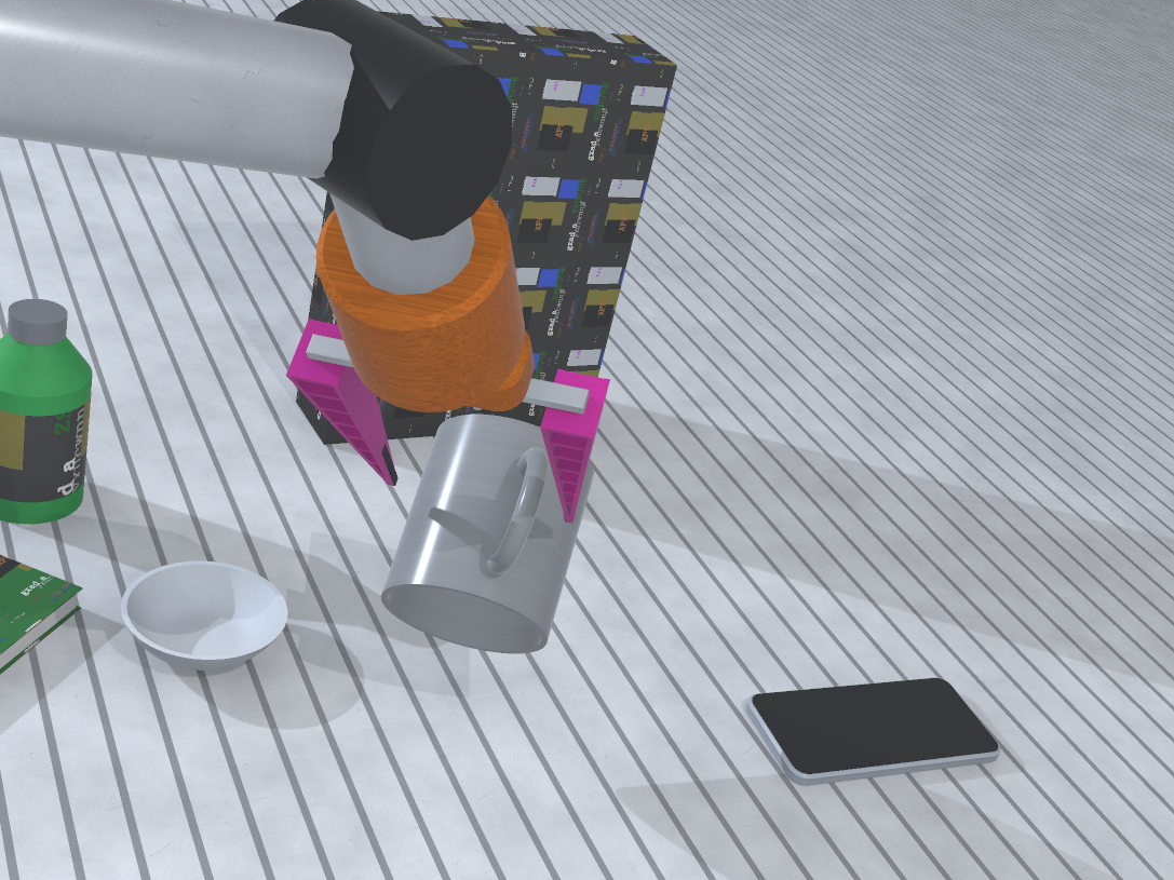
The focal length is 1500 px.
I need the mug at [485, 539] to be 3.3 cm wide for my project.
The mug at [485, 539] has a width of 8.2 cm.
